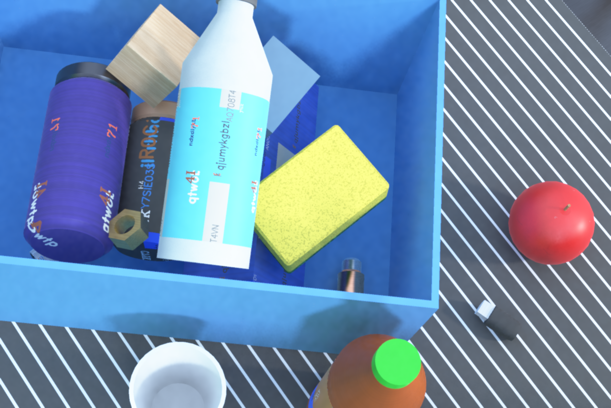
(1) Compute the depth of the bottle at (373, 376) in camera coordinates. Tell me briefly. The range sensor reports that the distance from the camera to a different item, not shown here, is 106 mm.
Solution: 657 mm.
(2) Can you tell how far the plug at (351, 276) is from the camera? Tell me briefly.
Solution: The depth is 855 mm.
